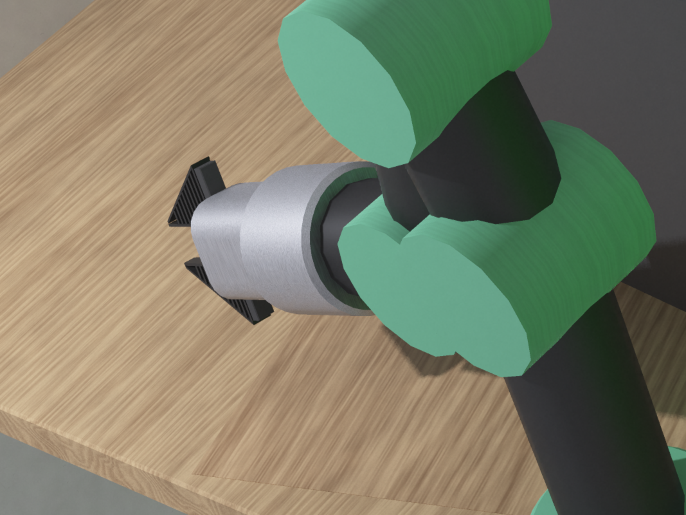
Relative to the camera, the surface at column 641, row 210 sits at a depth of 928 mm.
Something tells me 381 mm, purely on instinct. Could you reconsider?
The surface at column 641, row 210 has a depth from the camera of 928 mm.
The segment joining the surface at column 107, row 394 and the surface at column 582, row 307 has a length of 451 mm.
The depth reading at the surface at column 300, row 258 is 1056 mm.
